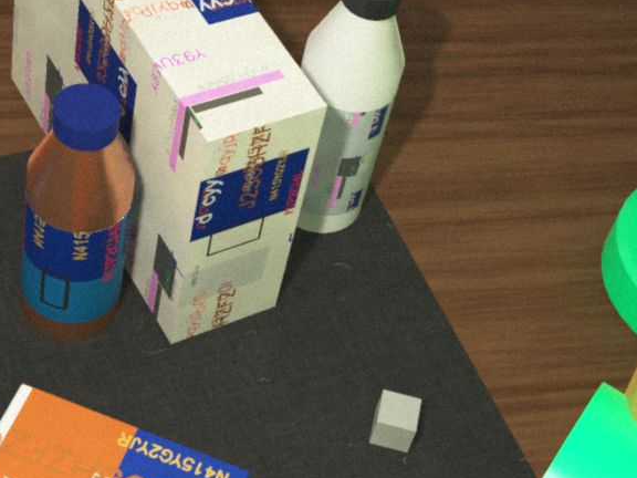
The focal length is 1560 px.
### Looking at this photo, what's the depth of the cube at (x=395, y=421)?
roughly 78 centimetres

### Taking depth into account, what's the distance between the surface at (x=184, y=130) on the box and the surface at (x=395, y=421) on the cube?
roughly 18.6 centimetres

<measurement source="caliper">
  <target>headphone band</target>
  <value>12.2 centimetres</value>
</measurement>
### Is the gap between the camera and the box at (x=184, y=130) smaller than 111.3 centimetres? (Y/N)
Y

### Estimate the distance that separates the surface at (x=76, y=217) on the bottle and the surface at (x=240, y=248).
roughly 8.9 centimetres

